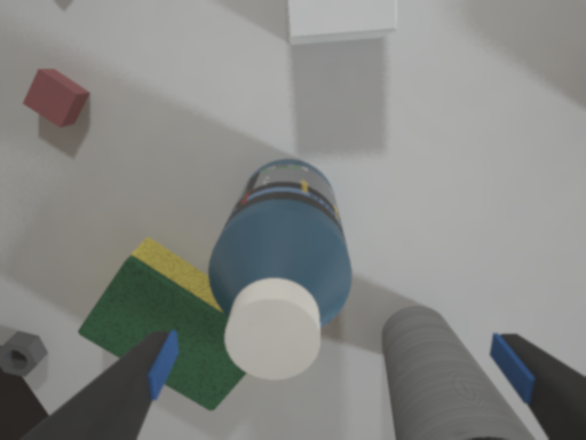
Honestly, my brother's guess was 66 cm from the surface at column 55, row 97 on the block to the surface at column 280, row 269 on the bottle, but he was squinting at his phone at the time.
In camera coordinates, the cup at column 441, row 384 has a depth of 20.5 cm.
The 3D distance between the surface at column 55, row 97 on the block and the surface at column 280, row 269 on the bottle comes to 17.1 cm.
